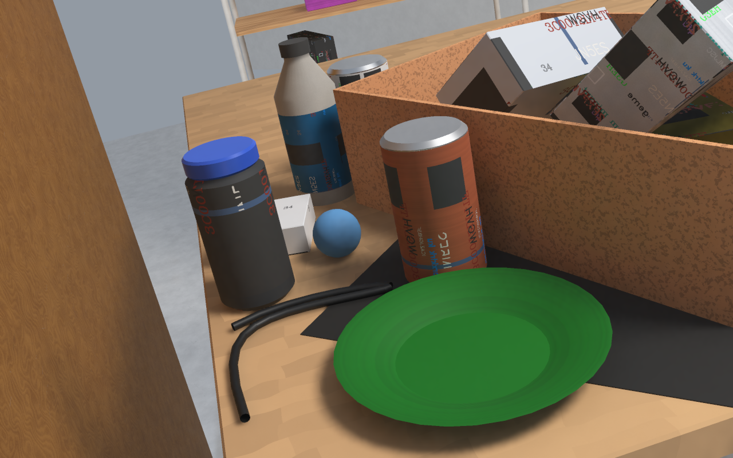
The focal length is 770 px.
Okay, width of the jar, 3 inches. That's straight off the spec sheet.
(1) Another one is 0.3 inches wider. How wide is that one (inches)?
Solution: 3.3
